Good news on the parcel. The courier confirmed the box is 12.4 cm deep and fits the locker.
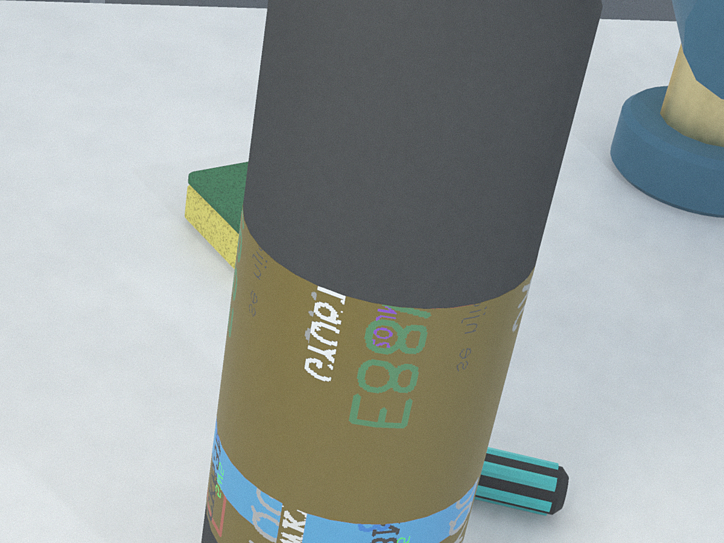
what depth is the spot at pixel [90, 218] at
Approximately 67.7 cm.

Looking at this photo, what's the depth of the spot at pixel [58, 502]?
Approximately 51 cm.

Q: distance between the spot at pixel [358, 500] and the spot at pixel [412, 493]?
Approximately 1.6 cm.

